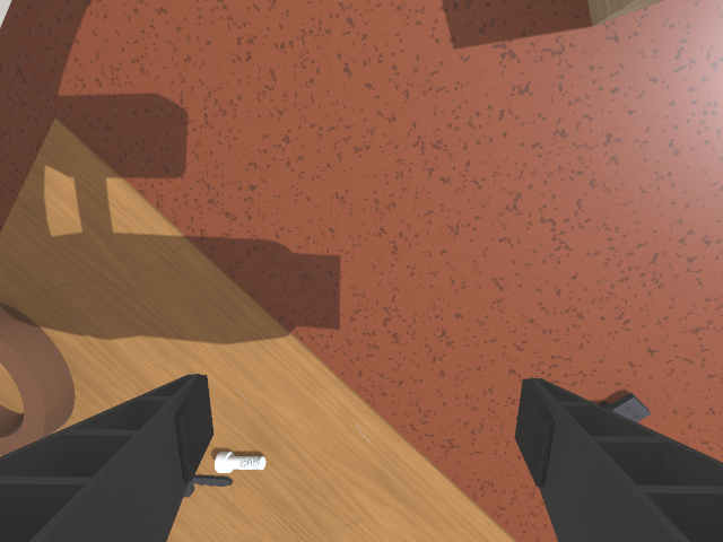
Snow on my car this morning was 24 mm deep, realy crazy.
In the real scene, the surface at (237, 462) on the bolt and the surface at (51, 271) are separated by 162 mm, point to point.
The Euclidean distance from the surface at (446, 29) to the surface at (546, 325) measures 138 mm.
